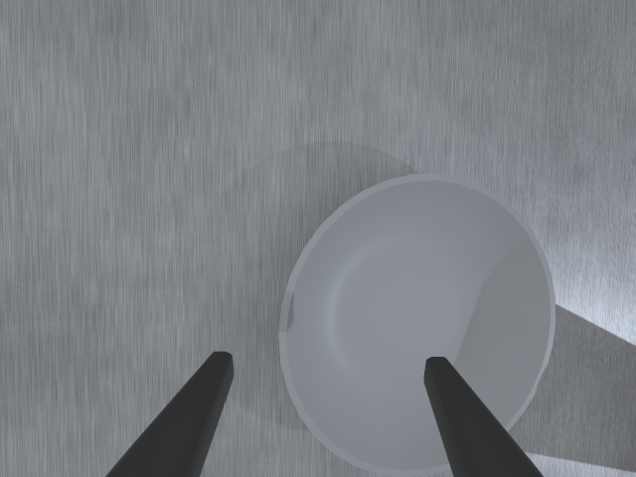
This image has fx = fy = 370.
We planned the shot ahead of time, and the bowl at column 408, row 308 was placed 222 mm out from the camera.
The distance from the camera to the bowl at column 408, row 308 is 222 mm.
